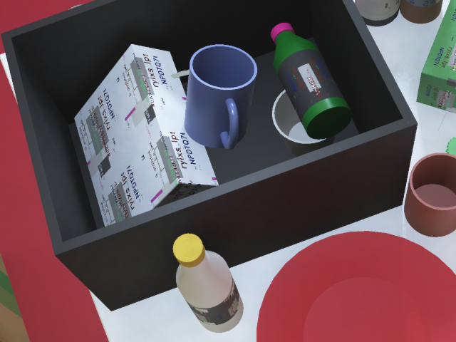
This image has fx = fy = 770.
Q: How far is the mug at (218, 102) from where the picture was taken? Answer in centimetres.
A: About 86.8 cm.
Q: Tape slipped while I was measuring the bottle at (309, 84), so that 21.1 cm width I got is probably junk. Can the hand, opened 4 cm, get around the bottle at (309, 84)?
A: No.
